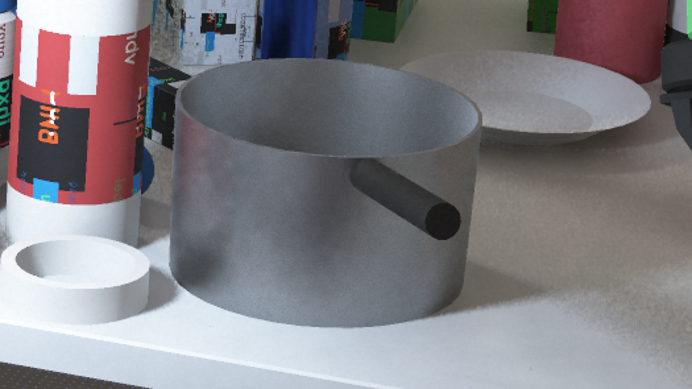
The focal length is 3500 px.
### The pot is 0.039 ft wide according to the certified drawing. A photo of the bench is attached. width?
I think there's been a mix-up: it looks like 0.6 ft, not 0.039 ft.

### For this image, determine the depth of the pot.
7.2 ft

